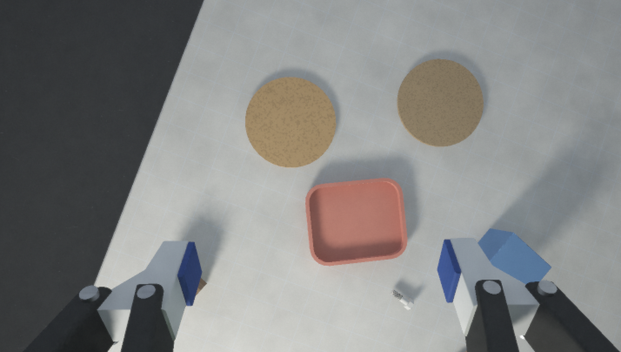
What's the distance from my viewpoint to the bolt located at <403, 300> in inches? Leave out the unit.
16.4

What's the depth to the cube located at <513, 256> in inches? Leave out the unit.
15

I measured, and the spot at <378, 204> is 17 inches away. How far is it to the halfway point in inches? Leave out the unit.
8.5

